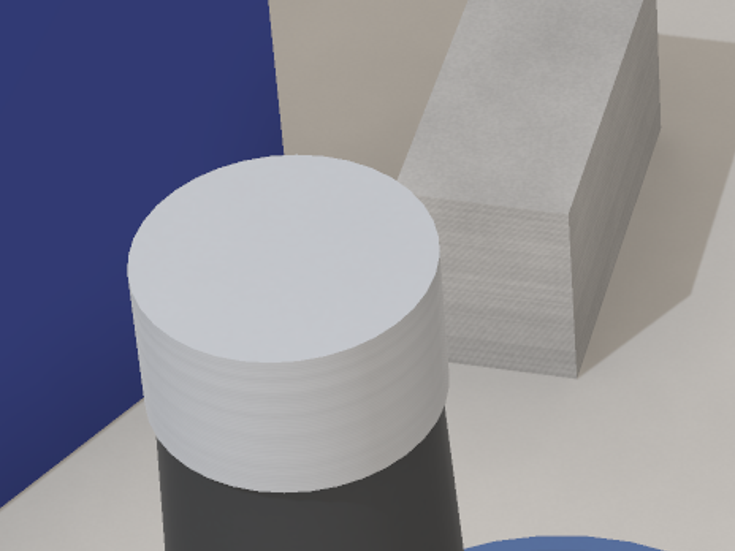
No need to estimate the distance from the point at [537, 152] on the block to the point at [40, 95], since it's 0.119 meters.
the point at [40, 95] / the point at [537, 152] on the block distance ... 0.119 meters
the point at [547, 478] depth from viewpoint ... 1.045 meters
